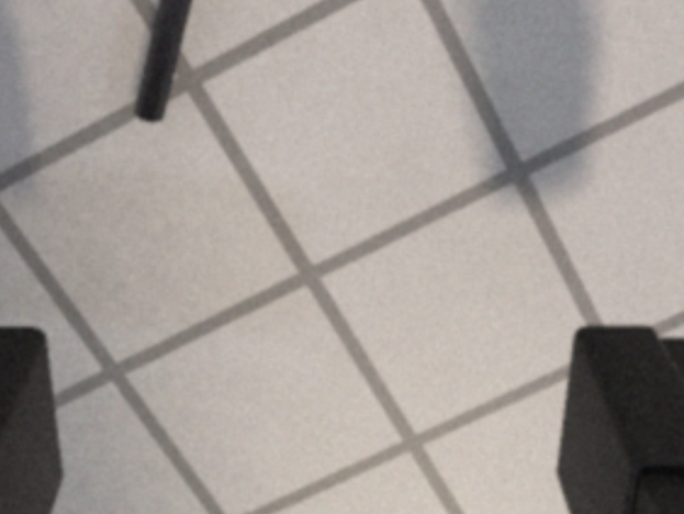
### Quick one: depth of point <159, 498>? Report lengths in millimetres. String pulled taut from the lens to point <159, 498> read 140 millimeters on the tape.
140 mm

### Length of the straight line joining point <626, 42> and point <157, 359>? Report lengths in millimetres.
71 mm

